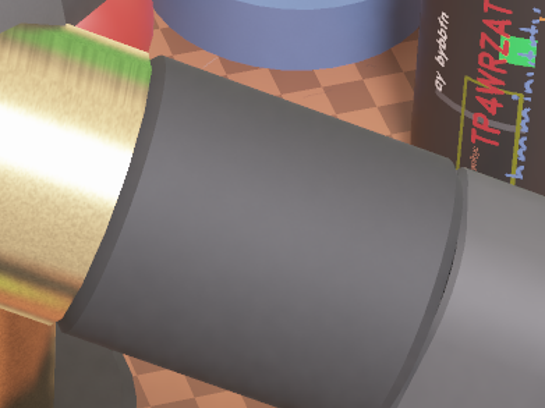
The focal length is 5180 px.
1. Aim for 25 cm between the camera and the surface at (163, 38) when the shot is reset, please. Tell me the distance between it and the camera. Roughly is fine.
About 157 cm from the camera.
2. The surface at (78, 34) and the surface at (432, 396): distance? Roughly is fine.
My estimate is 11 cm.
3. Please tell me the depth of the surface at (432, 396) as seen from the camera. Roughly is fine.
Estimated at 112 cm.
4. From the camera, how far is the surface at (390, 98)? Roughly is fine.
156 cm.
